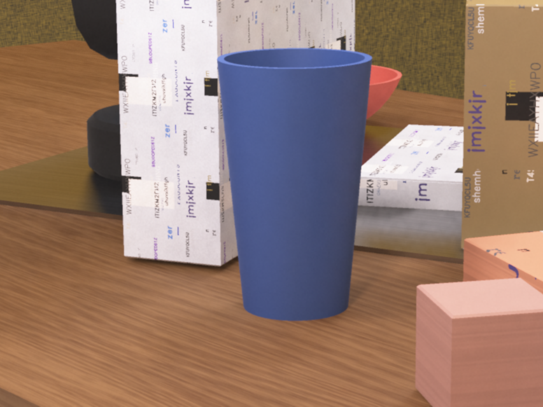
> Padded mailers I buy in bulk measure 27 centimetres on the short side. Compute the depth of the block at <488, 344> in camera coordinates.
About 54 centimetres.
